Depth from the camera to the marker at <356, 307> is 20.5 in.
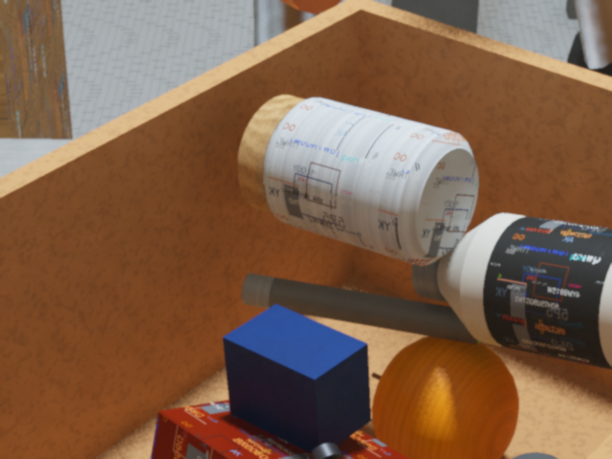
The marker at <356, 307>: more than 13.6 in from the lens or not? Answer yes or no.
yes
